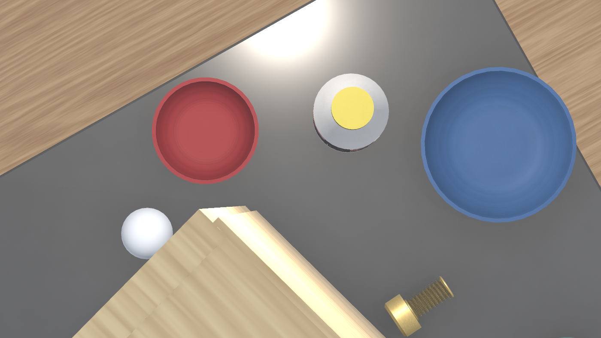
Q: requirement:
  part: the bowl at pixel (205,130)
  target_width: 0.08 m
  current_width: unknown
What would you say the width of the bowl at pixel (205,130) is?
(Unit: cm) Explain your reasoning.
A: Depth ≈ 154.2 cm
Opposite edges: (152, 130), (258, 130)
Size in the image = 258 − 152 = 106 px
Focal length ≈ 2000 px
Real size = depth × size in the image / focal length = 154.2 × 106 / 2000 = 8.2 cm
